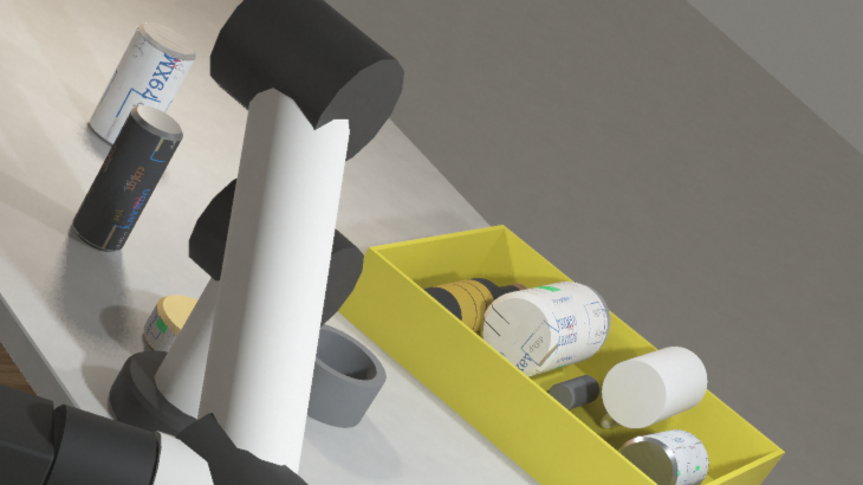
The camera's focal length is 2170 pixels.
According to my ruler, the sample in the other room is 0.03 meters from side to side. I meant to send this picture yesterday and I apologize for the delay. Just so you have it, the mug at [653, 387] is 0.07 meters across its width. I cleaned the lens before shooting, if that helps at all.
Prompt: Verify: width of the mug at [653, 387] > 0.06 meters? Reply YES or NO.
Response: YES

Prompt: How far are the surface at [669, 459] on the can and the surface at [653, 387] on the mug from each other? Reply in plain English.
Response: Between the surface at [669, 459] on the can and the surface at [653, 387] on the mug, the distance is 0.12 meters.

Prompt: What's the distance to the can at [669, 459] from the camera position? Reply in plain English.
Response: In camera coordinates, the can at [669, 459] has a depth of 2.16 meters.

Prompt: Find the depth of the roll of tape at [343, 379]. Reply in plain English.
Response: Measured from the camera, the roll of tape at [343, 379] is 2.01 meters away.

